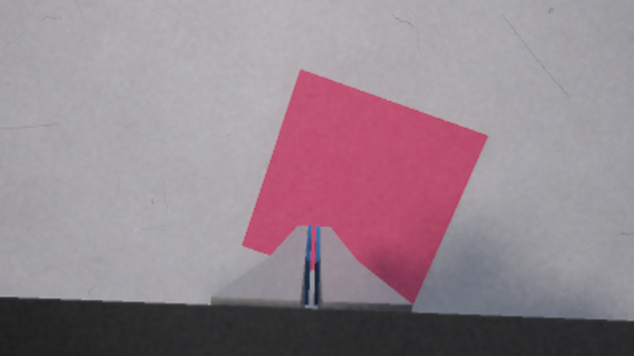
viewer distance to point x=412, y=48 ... 19.6cm.
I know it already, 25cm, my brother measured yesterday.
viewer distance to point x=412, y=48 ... 25cm.
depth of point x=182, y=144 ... 26.9cm.
